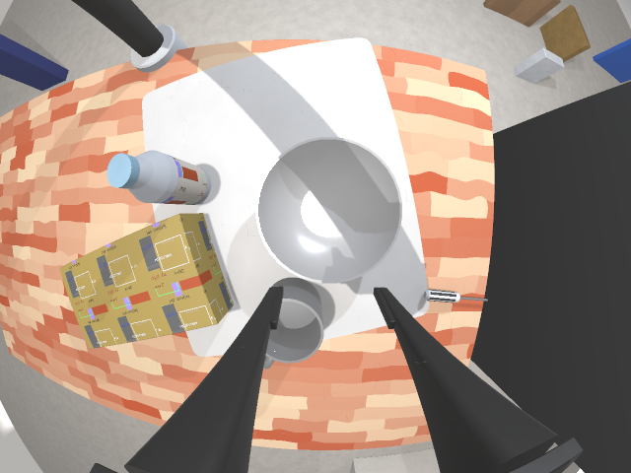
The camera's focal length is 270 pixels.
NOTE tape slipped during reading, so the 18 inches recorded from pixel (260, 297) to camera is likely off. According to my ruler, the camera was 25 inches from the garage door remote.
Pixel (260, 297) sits 14 inches from the camera.
